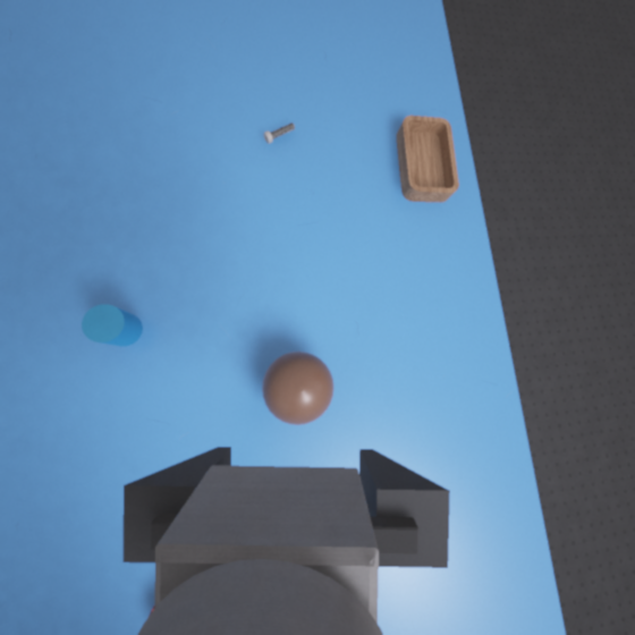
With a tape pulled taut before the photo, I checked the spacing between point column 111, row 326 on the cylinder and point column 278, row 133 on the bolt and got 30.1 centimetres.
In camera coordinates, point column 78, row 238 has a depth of 34.8 centimetres.
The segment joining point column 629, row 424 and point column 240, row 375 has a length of 174.1 centimetres.
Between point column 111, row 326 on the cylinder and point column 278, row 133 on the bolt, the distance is 30.1 centimetres.
